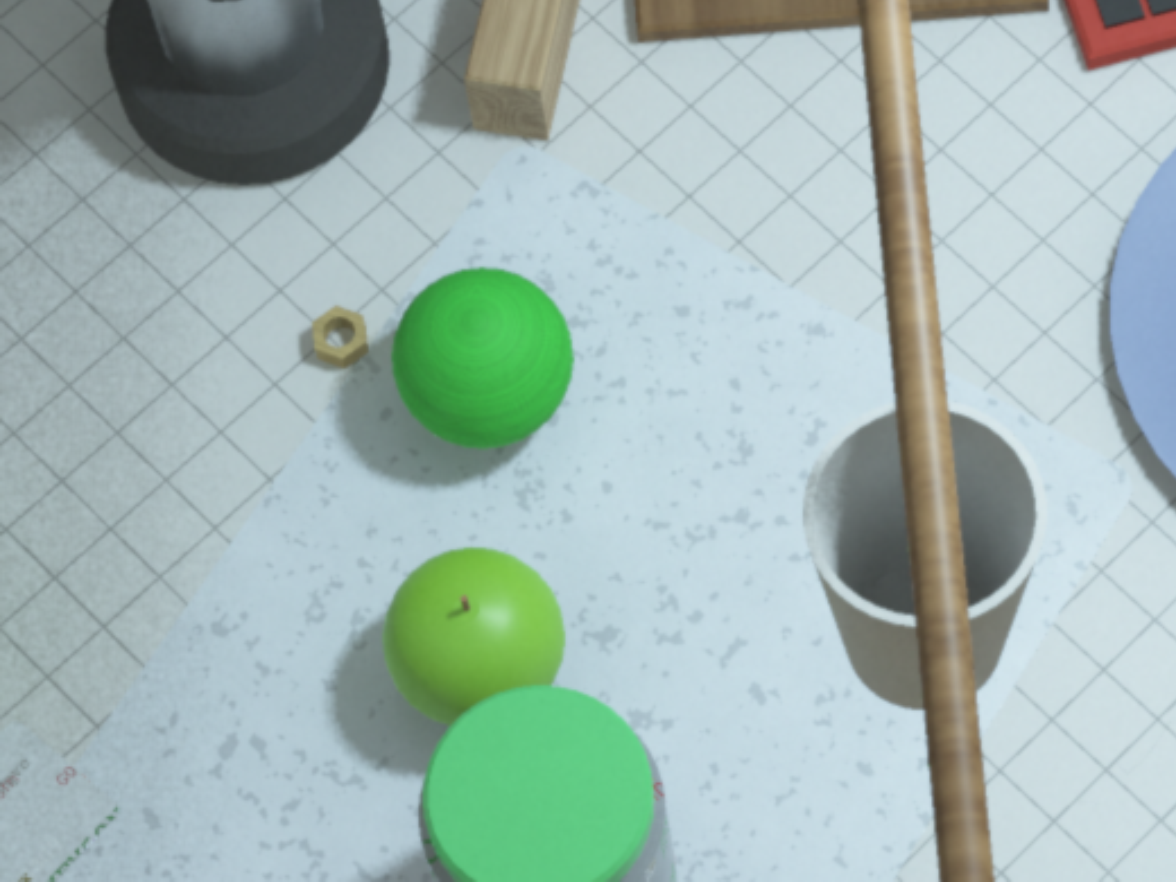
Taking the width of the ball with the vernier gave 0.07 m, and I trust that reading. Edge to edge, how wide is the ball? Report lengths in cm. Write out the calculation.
Real size ~ 7.0 cm (your figure)
Answer: 7.0 cm
